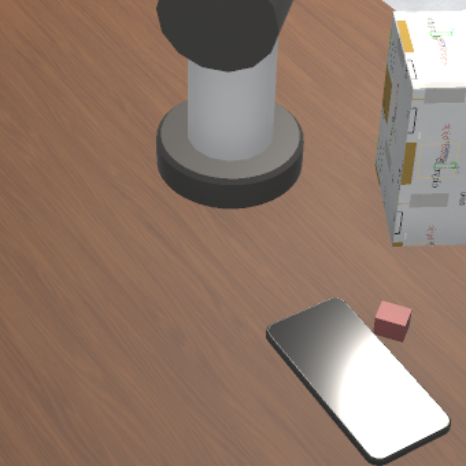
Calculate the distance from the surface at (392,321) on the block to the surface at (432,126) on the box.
about 0.156 m

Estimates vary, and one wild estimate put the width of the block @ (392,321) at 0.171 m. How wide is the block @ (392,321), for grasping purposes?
about 0.027 m

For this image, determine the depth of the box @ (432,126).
about 1.123 m

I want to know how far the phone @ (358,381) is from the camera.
about 1.08 m

